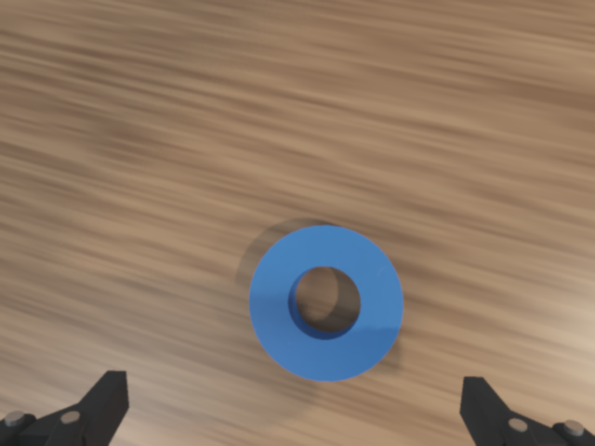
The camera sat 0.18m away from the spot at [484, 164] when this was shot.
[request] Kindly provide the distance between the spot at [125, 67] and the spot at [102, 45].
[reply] 0.015m
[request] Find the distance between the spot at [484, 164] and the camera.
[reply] 0.18m from the camera.
